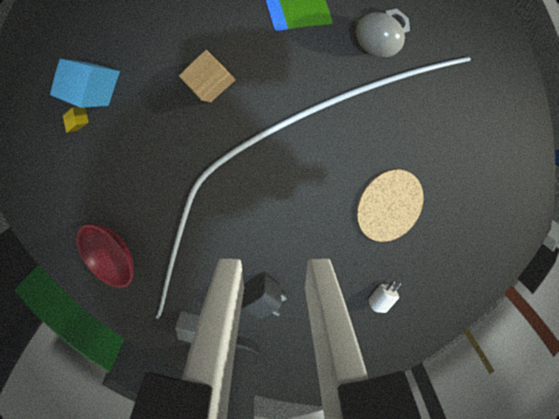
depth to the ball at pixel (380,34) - 11.4cm
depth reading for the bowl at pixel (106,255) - 23cm
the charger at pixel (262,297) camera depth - 21.3cm
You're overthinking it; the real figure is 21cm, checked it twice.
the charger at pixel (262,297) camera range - 21cm
